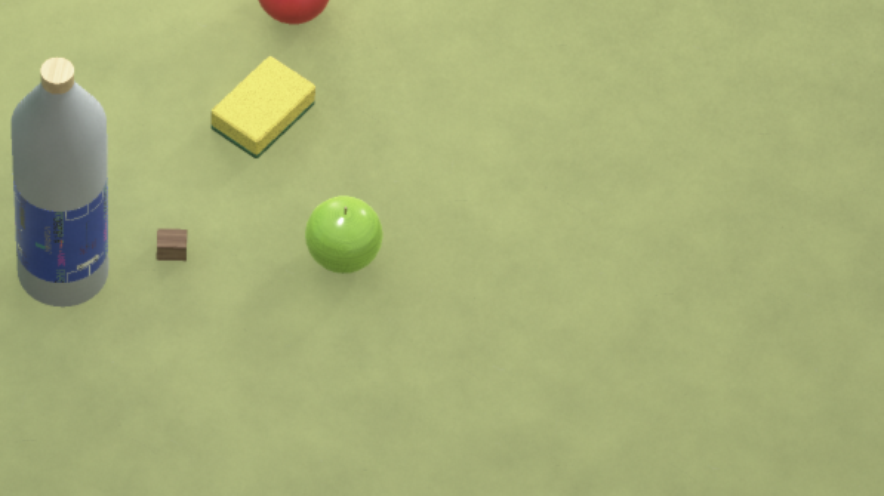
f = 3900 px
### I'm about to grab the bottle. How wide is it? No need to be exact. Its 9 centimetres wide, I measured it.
9 centimetres.

